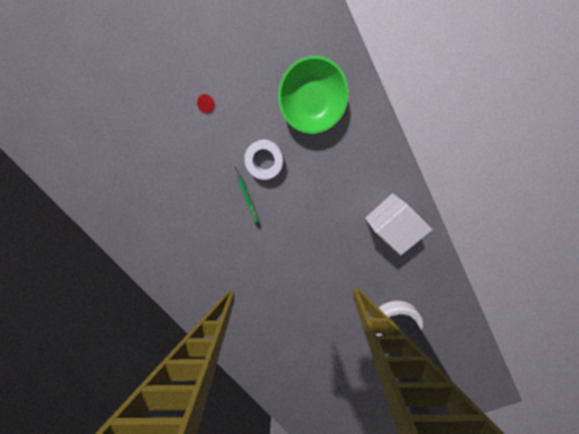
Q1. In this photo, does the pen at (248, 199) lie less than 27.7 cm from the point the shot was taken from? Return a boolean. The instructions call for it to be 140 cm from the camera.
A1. false

